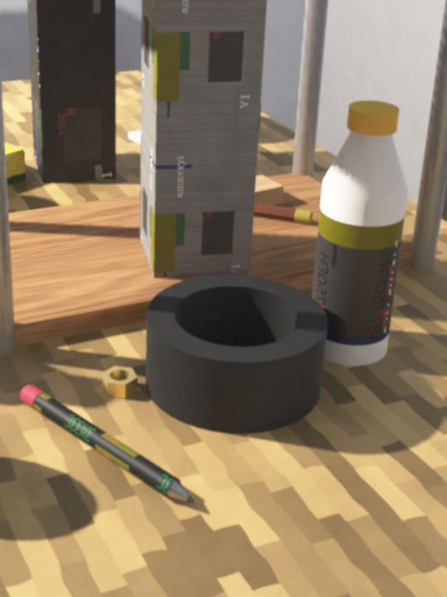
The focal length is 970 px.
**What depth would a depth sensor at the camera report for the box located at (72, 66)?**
It's roughly 85.4cm from the lens.

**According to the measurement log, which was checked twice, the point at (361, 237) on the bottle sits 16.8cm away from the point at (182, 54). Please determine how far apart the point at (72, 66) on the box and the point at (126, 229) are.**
18.2cm

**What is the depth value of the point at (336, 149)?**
284.5cm from the camera.

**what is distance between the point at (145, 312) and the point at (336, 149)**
Straight line: 225.6cm.

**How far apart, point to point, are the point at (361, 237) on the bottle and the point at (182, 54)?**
The answer is 16.8cm.

